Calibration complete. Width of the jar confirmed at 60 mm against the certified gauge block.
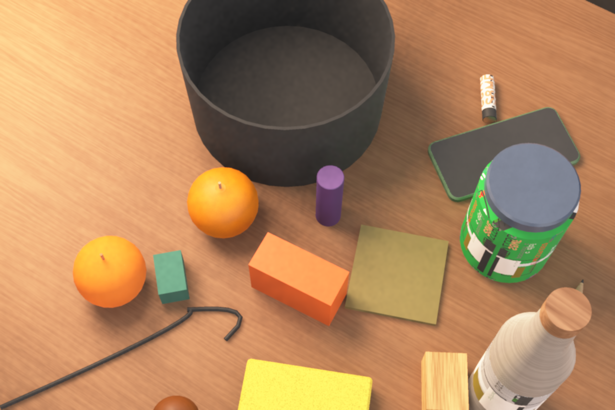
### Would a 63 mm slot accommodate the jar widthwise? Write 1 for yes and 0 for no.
1

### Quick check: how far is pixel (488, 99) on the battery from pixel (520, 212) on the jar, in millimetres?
Straight line: 155 mm.

